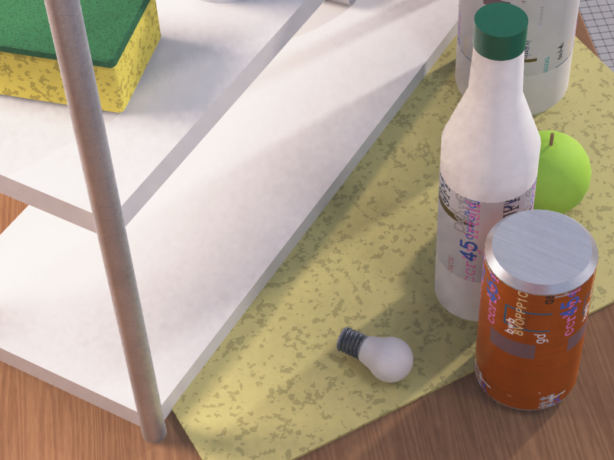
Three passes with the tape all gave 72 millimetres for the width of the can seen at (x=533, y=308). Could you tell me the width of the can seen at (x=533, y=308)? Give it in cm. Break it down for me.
Physical size: about 7.2 cm (your figure)
No estimate is needed, so the answer is 7.2 cm.
